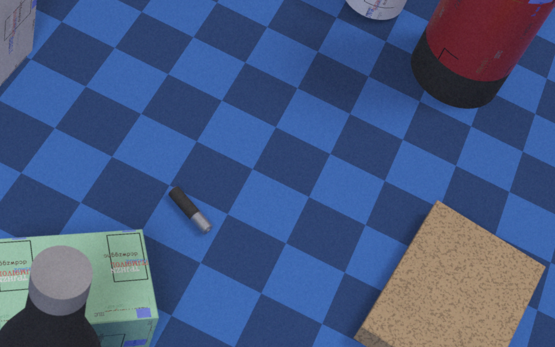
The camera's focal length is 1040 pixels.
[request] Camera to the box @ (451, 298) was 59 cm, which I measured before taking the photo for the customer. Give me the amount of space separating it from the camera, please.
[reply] 59 cm.
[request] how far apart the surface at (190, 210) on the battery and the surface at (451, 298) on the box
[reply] 15.6 cm.
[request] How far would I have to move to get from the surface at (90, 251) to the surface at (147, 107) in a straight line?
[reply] 14.7 cm.
